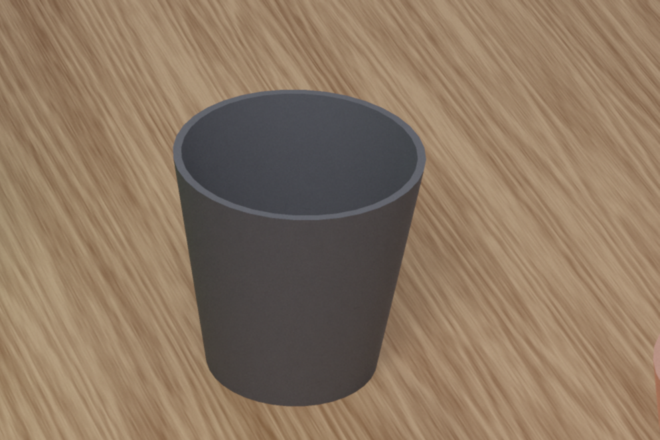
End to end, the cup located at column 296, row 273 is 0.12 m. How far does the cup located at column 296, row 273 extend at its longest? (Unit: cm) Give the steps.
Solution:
True size = 12.0 cm (your figure)
No estimate is needed, so the answer is 12.0 cm.
